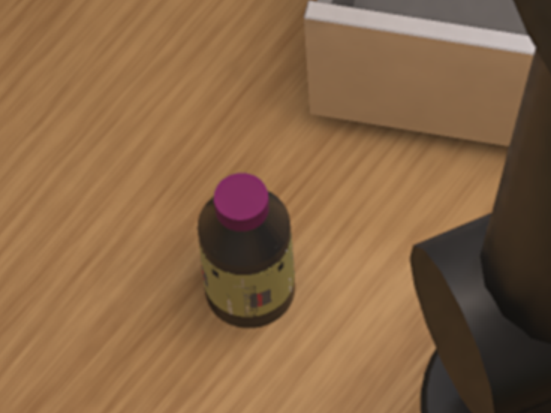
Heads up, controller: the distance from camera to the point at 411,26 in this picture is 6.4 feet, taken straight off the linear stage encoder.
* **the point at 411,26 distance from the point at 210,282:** 0.6 feet
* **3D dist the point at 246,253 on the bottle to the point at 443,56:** 0.5 feet
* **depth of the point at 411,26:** 6.4 feet
